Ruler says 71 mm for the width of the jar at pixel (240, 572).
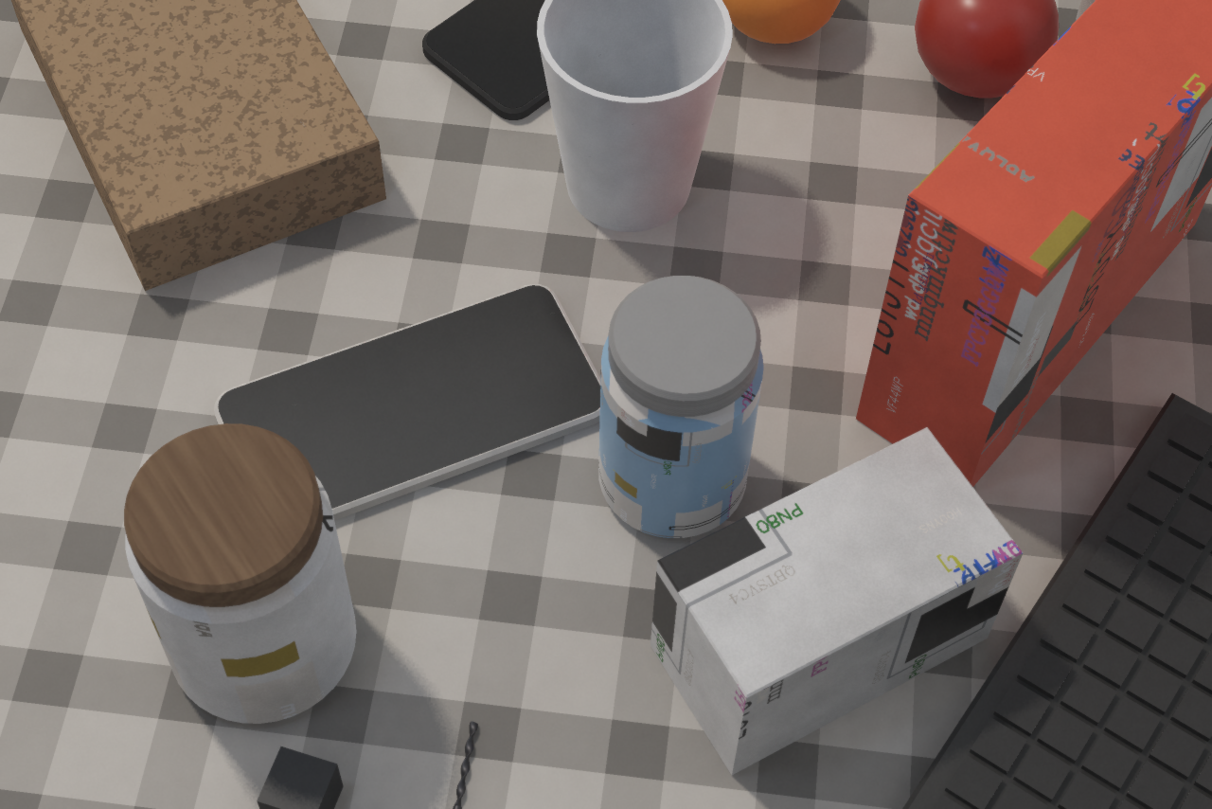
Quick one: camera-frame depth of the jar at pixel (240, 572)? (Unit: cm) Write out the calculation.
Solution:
True size = 7.1 cm (as stated)
Edge pixels: (143, 600), (339, 547)
Apparent size = sqrt((339 - 143)**2 + (600 - 547)**2) = 203 px
Focal length ~ 1910 px
Depth = focal length * true size / apparent size = 1910 * 7.1 / 203 = 66.8 cm
